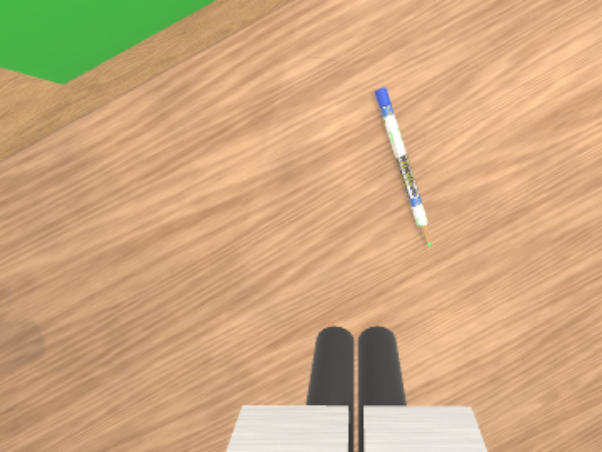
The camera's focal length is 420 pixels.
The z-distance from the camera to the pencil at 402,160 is 36 cm.
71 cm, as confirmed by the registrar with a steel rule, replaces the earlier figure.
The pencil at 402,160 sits 71 cm from the camera.
